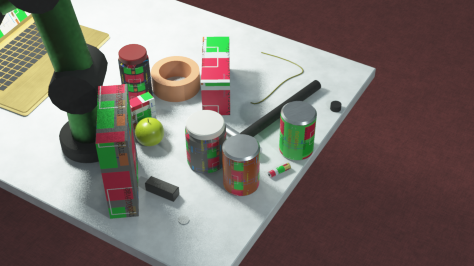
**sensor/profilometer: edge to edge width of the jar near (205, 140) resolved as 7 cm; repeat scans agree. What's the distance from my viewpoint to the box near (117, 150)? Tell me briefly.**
The depth is 113 cm.

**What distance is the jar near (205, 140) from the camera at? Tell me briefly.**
That's 126 cm.

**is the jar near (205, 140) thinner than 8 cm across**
yes

